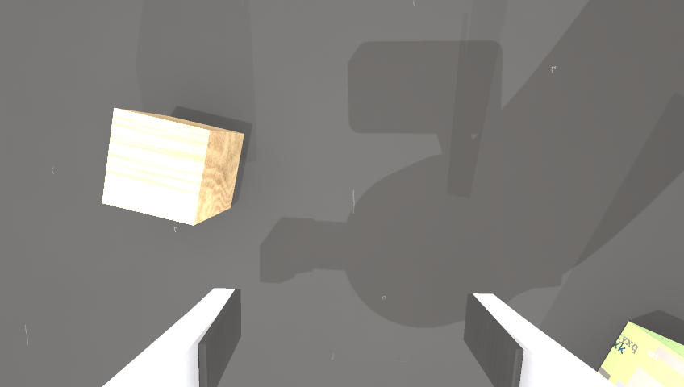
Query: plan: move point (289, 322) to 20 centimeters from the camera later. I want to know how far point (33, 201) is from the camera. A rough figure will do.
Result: 18 centimeters
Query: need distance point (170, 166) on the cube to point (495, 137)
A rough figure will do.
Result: 14 centimeters
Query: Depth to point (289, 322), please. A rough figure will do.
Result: 18 centimeters
